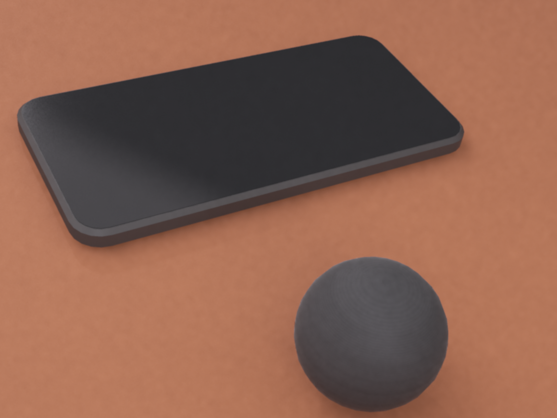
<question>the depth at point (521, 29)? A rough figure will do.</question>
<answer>About 43 cm</answer>
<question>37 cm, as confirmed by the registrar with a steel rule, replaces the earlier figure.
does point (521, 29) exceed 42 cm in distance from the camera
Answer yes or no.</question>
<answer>No</answer>
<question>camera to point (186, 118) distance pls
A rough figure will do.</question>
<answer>About 29 cm</answer>
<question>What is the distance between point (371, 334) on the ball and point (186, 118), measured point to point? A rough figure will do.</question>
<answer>About 12 cm</answer>
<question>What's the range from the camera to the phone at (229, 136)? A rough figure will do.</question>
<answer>About 29 cm</answer>
